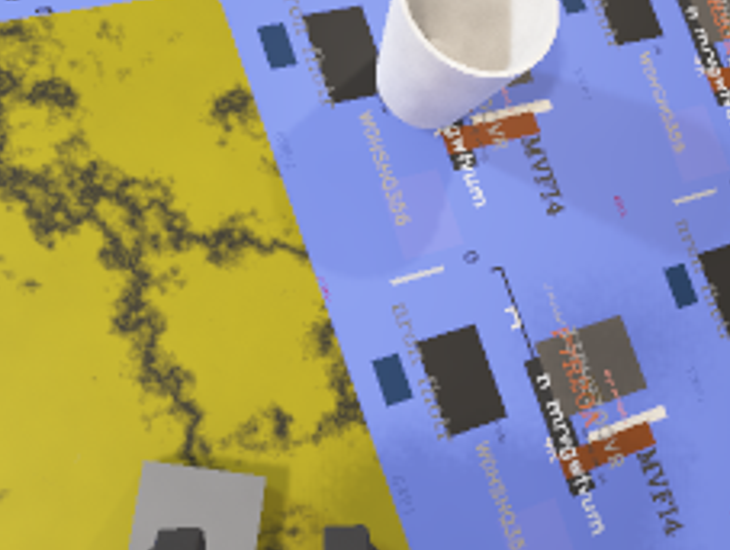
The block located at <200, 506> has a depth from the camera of 0.325 m.
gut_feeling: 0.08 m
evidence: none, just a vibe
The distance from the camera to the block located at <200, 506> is 0.325 m.
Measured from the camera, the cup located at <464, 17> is 0.462 m away.
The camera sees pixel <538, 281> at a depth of 0.457 m.
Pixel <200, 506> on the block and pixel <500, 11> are 0.318 m apart.
